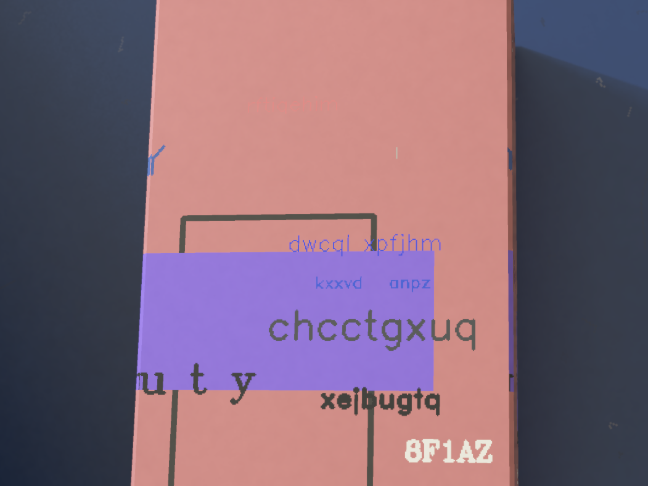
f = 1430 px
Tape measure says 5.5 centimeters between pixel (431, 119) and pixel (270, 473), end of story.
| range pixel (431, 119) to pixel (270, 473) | 5.5 centimeters |
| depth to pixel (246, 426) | 19.8 centimeters |
